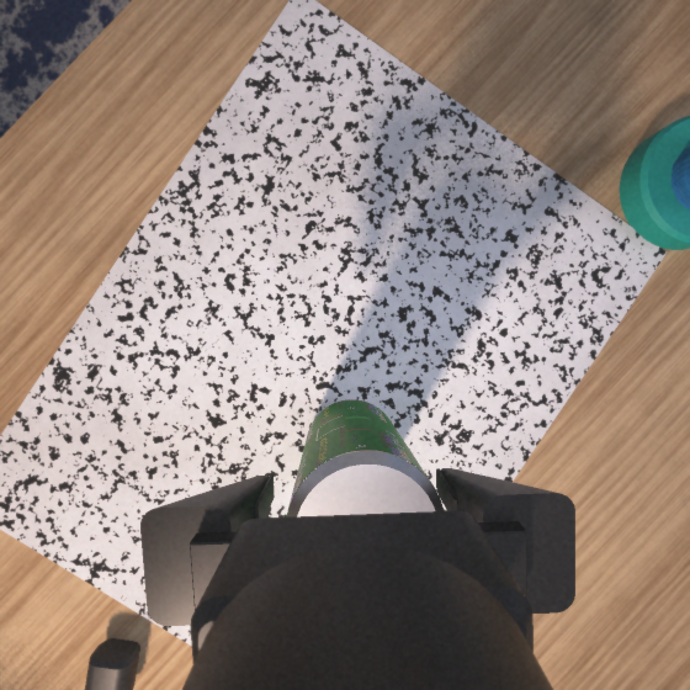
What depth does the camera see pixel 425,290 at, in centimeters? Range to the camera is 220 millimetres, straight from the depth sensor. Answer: 22 centimetres
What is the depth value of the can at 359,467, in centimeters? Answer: approximately 11.8 centimetres
